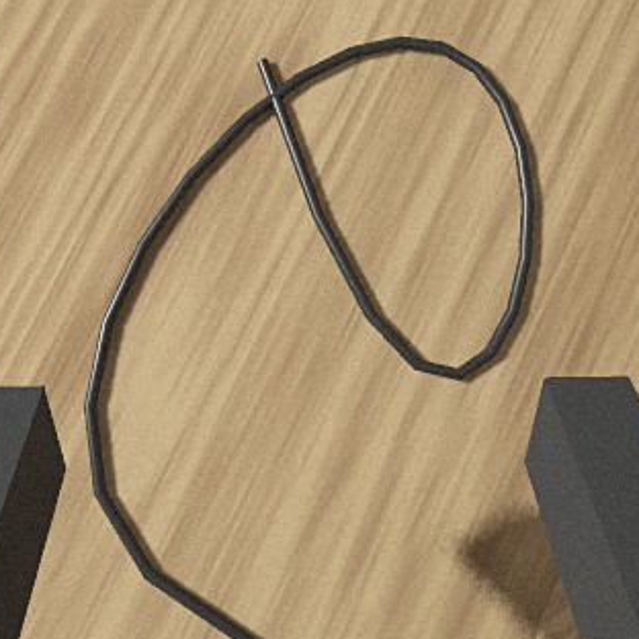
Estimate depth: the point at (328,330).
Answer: 0.226 m.
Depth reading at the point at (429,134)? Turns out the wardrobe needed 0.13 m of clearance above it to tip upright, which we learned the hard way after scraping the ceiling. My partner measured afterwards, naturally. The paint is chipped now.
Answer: 0.231 m.
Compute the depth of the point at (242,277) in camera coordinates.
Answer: 0.228 m.
